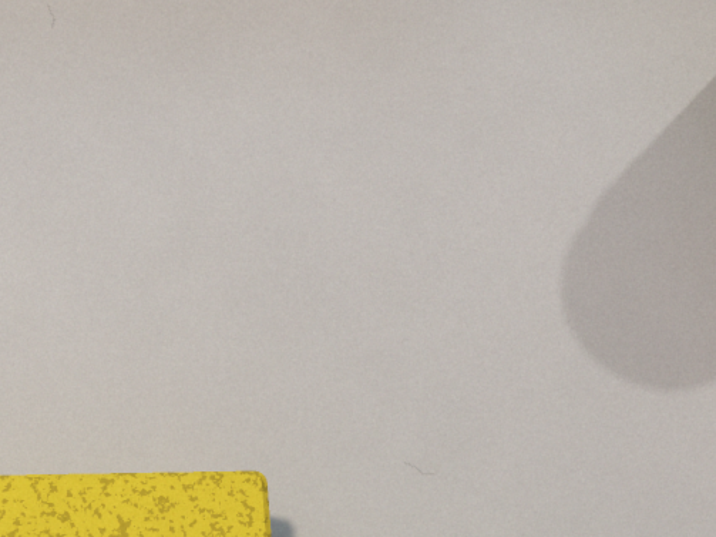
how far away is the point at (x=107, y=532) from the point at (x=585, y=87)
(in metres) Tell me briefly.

Looks like 0.233 meters.

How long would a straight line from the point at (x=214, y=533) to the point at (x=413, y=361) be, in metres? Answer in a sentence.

I'd say 0.105 meters.

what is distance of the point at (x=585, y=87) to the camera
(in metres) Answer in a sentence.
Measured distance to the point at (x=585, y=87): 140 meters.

That 140 meters doesn't fit this picture. I'd estimate 1.155 meters.

